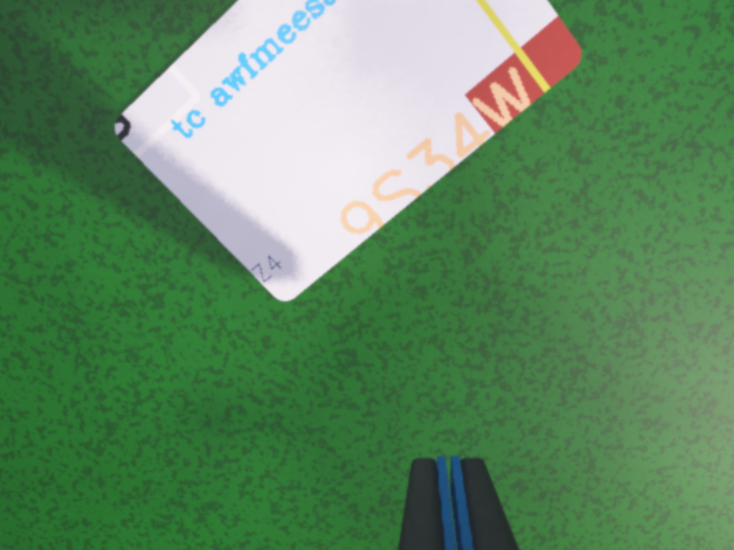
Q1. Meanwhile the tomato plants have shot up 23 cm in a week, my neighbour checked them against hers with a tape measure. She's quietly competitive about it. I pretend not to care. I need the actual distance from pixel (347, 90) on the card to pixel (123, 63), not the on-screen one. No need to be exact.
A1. I'd say 5 cm.

